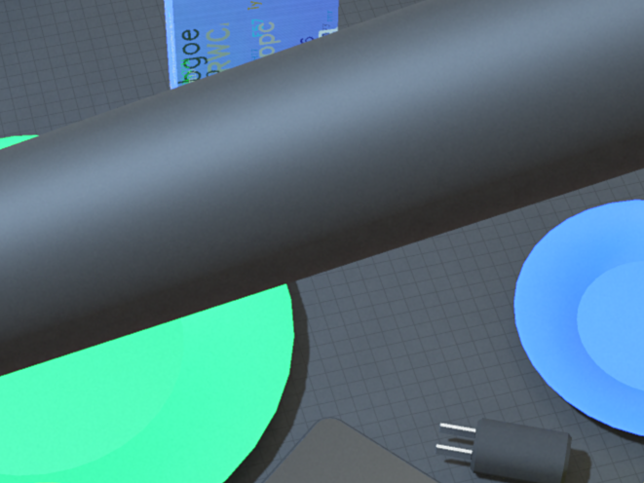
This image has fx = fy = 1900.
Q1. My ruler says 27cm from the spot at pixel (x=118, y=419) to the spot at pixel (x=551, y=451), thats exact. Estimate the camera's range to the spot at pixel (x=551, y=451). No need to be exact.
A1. 115cm

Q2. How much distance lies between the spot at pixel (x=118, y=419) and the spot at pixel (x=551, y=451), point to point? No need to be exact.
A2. 27cm

